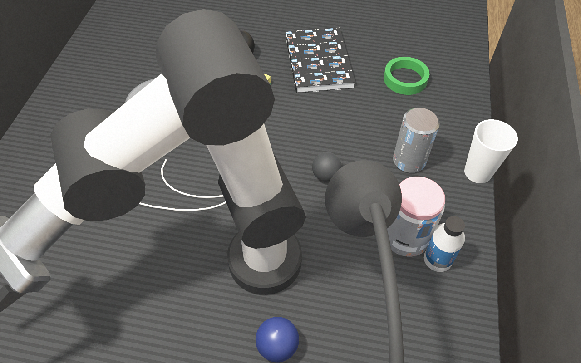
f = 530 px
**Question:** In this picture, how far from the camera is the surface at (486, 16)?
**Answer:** It's 52.7in away.

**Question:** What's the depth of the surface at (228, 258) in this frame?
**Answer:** 35.1in, roughly.

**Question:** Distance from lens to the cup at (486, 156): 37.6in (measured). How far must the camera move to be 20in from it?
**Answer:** It works out to 17.6in.

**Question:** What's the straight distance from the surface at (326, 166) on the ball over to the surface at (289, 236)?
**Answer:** Straight line: 9.6in.

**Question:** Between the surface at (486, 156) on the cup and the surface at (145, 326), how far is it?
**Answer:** Straight line: 25.9in.

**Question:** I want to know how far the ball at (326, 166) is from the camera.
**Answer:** 38.8in.

